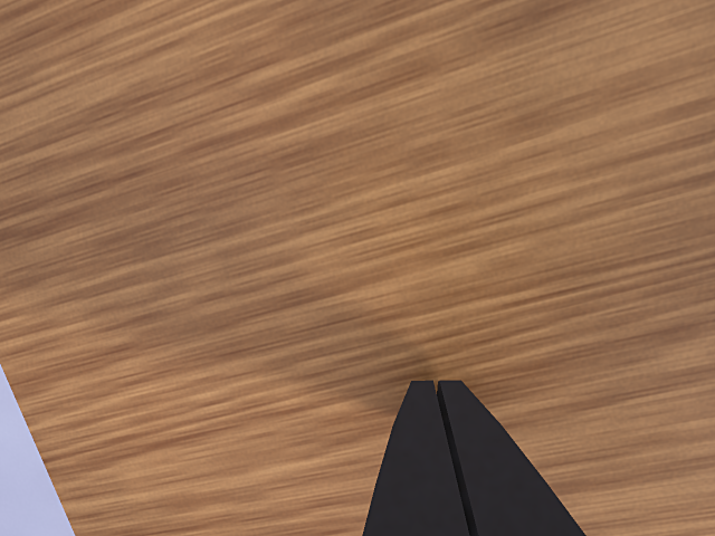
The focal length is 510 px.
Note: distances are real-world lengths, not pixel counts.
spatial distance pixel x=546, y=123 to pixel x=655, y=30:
2 centimeters.
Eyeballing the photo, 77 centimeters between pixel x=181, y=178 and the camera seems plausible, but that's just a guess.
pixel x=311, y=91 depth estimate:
9 centimeters.
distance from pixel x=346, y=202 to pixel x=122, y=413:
6 centimeters.
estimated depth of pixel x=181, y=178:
9 centimeters.
